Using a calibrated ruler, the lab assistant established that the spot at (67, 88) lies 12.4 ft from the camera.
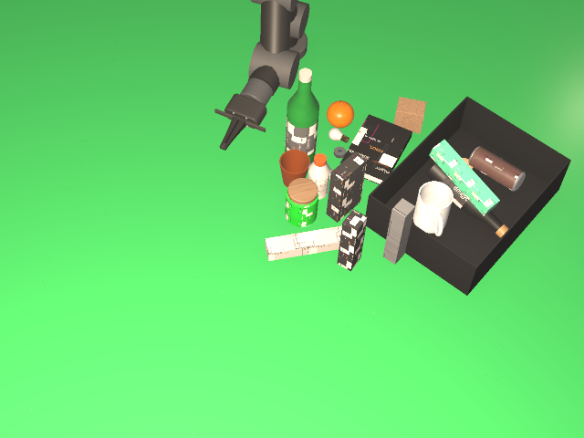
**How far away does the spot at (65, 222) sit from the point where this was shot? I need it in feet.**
11.4

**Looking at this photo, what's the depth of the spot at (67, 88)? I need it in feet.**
12.4

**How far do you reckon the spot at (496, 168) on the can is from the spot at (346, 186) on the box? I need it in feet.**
1.7

